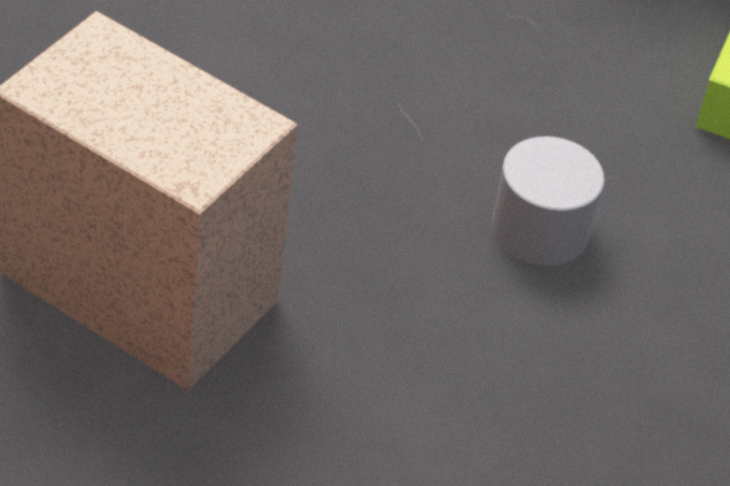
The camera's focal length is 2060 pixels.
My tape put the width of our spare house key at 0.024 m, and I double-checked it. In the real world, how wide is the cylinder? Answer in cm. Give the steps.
Depth ≈ 72.8 cm
Endpoints: (497, 190), (596, 212)
Span in the image = √((596 - 497)² + (212 - 190)²) = 101 px
True span = depth × span in the image / focal length = 72.8 × 101 / 2060 = 3.6 cm
